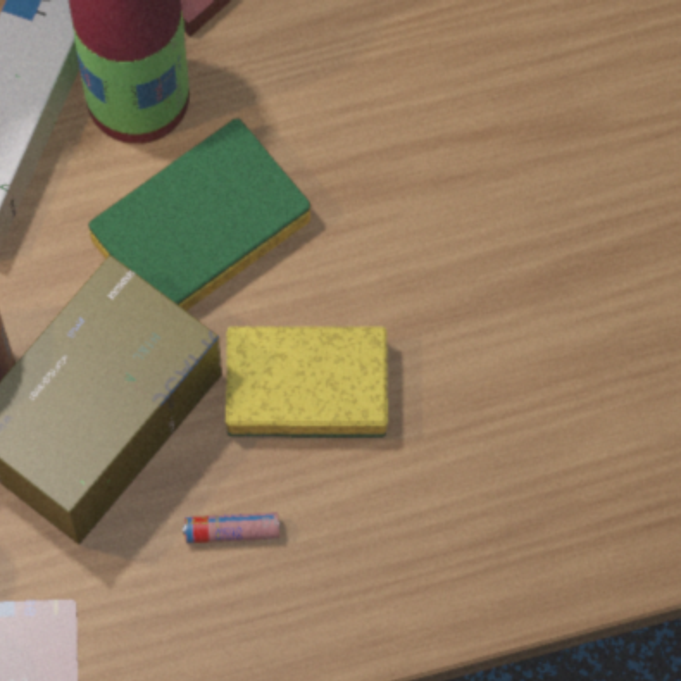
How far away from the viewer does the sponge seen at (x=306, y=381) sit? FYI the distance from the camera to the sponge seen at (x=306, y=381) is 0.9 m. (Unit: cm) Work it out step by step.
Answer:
Distance from the camera = 90.0 cm (from the question)
Answer: 90.0 cm
